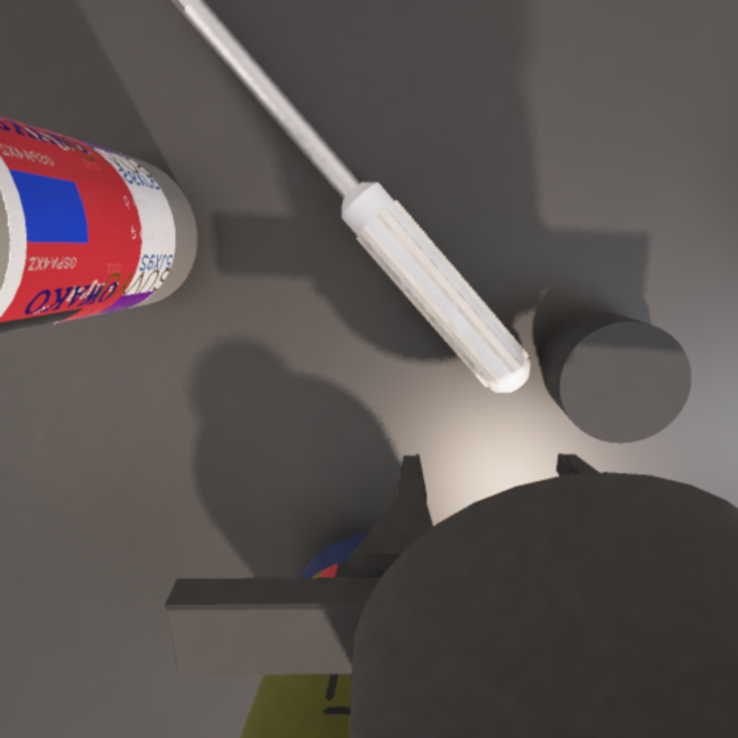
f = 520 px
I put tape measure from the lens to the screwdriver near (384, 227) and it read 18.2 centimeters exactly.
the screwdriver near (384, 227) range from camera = 18.2 centimeters
